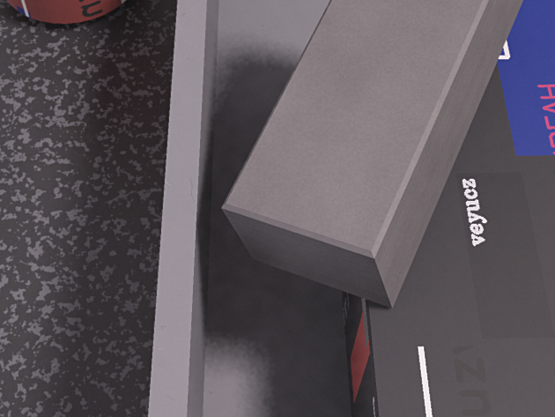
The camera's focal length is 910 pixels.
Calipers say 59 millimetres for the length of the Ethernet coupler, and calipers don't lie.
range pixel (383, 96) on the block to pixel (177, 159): 65 millimetres.
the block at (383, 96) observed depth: 256 millimetres.
